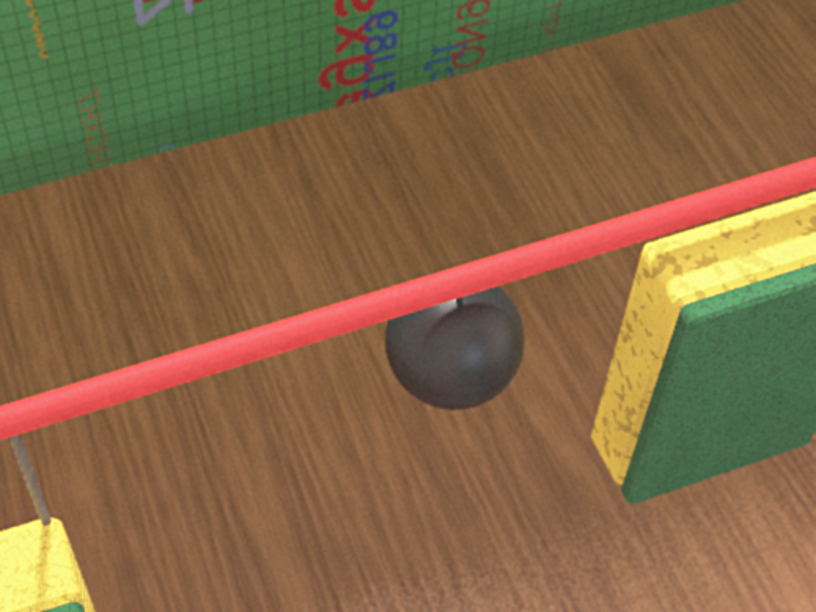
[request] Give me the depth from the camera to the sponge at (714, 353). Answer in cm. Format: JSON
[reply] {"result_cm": 34.9}
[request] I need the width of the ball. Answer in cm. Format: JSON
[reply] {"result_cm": 3.3}
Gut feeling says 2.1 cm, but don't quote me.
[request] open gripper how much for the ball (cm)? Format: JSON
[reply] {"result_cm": 3.3}
